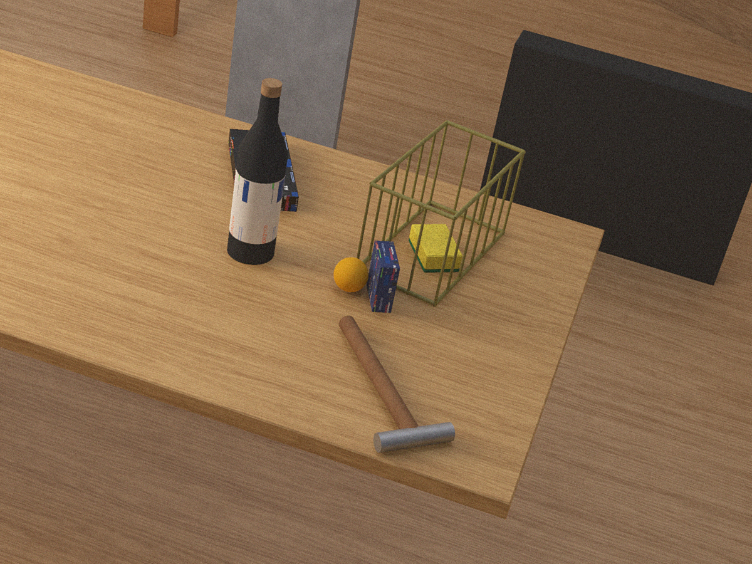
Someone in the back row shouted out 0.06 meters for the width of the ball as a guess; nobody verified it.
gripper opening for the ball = 0.05 meters
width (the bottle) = 0.07 meters
